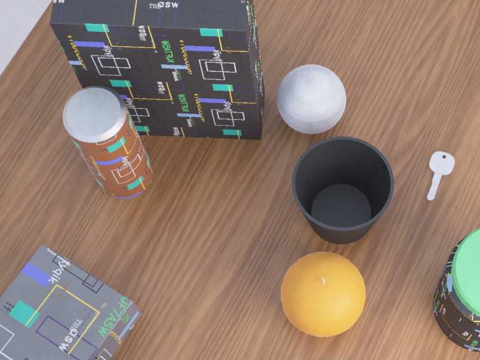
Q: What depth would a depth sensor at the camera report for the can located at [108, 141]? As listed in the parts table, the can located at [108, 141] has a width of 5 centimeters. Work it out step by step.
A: Real span = 5.0 cm (as stated)
Edges: (82, 155), (136, 129)
Span in pixels = √((136 - 82)² + (155 - 129)²) = 60 px
Focal length ≈ 900 px
Depth = focal length × real span / span in pixels = 900 × 5.0 / 60 = 75.0 cm
